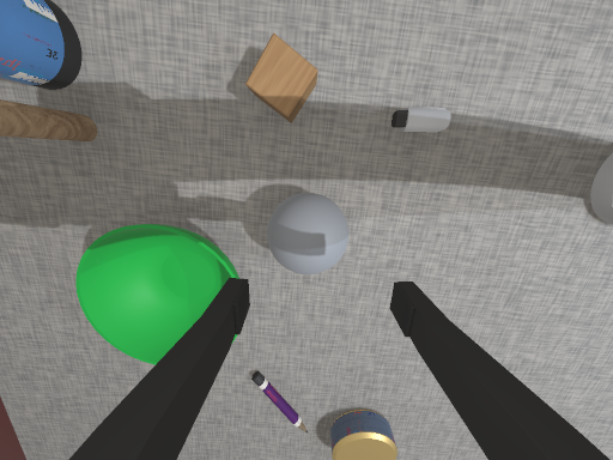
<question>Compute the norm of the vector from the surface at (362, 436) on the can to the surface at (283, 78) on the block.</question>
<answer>Approximately 39.4 centimetres.</answer>
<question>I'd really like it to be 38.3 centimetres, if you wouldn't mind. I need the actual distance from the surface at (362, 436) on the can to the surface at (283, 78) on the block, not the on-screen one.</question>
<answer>roughly 39.4 centimetres</answer>
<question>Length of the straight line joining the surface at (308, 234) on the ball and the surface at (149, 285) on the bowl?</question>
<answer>20.1 centimetres</answer>
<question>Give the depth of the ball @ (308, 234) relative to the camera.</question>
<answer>16.9 centimetres.</answer>
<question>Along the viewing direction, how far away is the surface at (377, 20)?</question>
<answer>About 18.6 centimetres from the camera.</answer>
